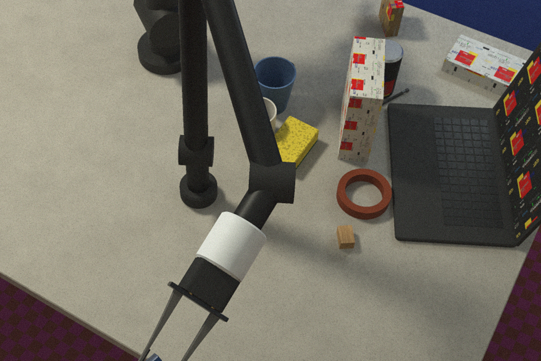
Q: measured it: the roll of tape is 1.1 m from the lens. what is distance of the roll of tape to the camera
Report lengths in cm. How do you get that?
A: Distance from the camera ≈ 110.0 cm, as given
Answer: 110.0 cm
